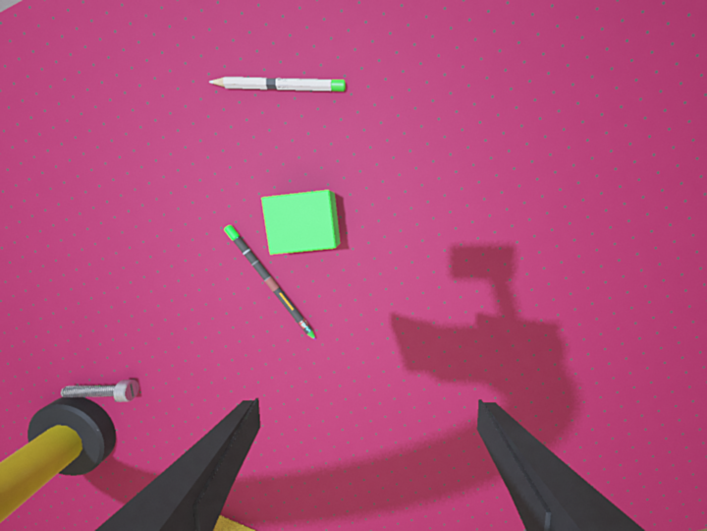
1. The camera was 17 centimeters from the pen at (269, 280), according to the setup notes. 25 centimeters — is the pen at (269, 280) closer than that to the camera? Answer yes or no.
yes
